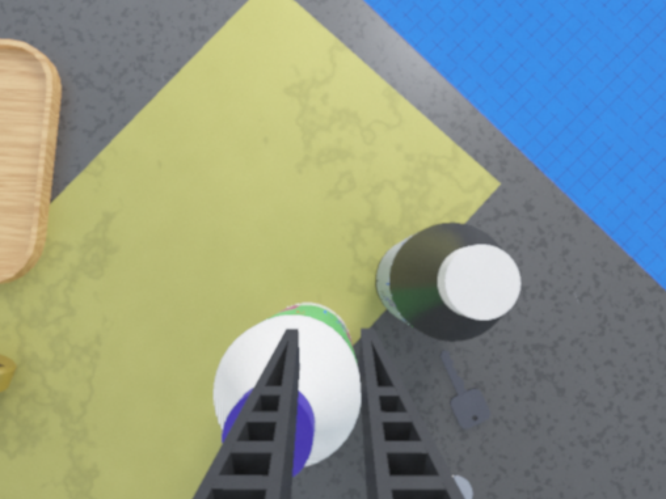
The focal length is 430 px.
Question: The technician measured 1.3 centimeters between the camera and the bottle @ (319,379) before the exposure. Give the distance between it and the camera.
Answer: That 1.3 centimeters doesn't fit this picture. I'd estimate 17 centimeters.

